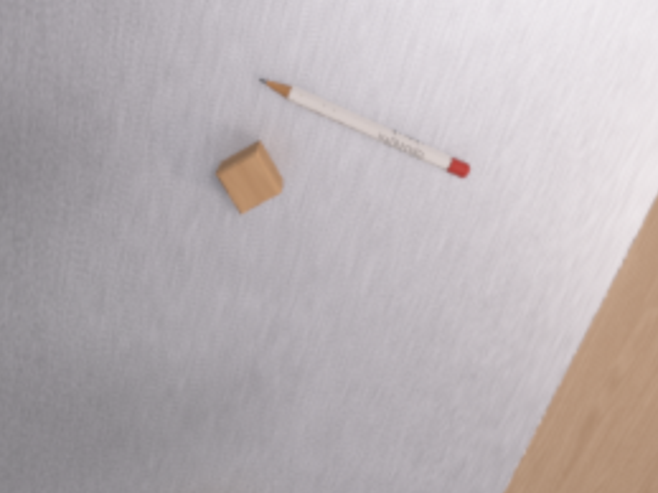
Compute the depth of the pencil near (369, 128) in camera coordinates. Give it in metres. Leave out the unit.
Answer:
0.379
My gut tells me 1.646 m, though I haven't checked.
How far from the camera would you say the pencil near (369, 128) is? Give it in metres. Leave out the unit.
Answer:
0.379
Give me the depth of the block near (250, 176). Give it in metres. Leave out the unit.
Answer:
0.371
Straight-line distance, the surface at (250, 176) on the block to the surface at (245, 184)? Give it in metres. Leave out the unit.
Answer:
0.004
